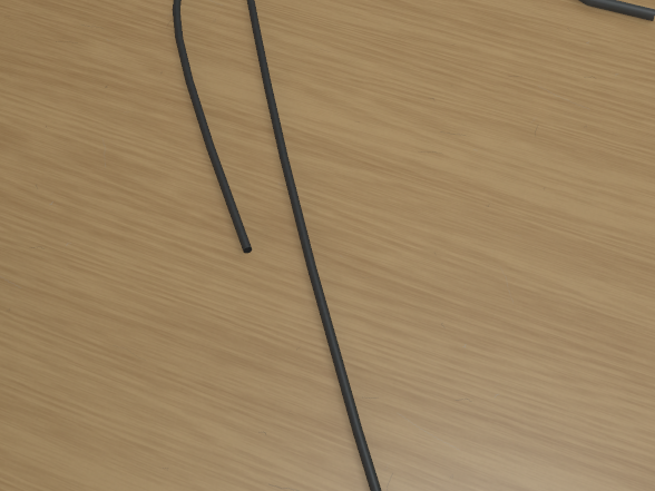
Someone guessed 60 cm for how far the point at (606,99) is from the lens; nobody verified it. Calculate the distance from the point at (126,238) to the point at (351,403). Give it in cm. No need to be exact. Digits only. 11
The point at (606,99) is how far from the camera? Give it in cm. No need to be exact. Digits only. 47
